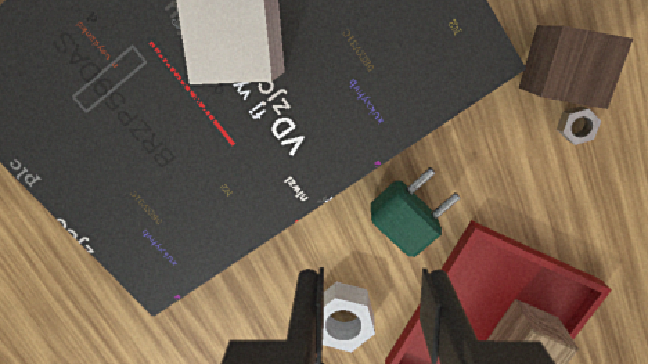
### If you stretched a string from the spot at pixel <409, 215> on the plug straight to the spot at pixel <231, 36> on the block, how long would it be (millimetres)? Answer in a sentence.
My estimate is 115 mm.

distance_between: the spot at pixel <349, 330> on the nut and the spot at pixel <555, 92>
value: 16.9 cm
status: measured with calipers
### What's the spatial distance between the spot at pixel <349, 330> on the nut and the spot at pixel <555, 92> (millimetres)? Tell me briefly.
169 mm, as you mentioned.

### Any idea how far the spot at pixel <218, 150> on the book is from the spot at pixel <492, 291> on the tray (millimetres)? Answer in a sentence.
It comes to 171 mm.

